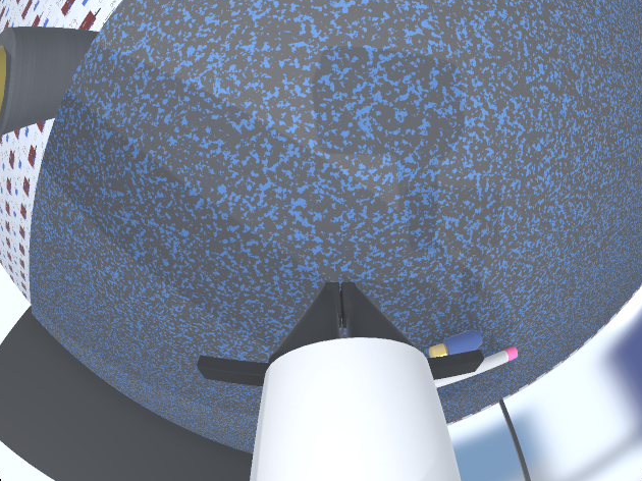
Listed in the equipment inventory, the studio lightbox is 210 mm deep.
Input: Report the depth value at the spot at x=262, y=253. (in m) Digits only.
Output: 0.129
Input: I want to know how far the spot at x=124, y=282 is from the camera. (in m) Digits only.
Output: 0.144
